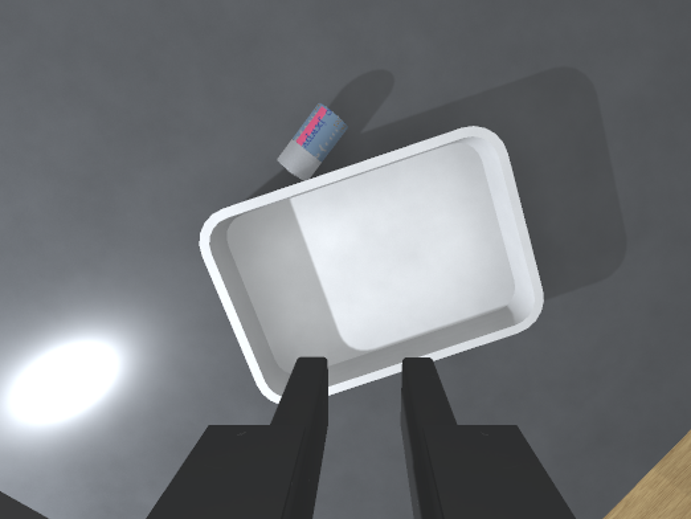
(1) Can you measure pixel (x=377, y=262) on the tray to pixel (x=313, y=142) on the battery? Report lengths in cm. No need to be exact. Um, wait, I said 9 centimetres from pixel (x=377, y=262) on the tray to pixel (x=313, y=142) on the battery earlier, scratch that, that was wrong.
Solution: 10 centimetres
